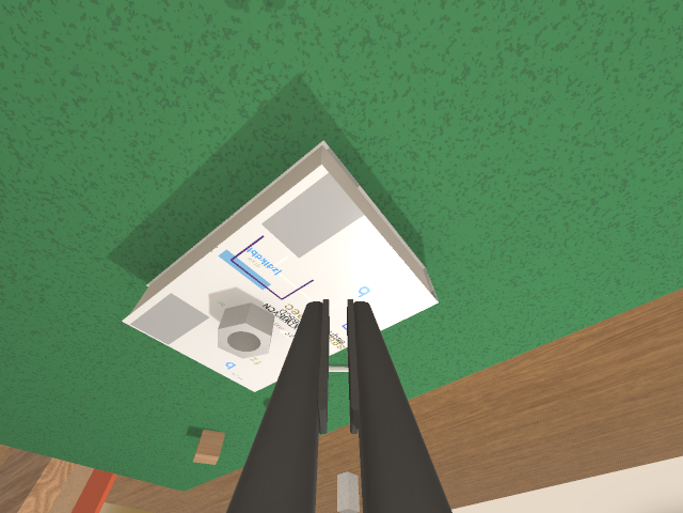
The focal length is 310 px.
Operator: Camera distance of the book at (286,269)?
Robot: Somewhere near 18.3 cm.
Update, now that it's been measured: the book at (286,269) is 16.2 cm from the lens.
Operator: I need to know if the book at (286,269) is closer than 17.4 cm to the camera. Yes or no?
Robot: yes
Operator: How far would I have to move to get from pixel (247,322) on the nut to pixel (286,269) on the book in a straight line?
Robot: Straight line: 3.6 cm.
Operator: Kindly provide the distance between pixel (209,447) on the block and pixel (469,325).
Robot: It comes to 29.7 cm.
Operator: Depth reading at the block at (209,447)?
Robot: It's 33.2 cm away.
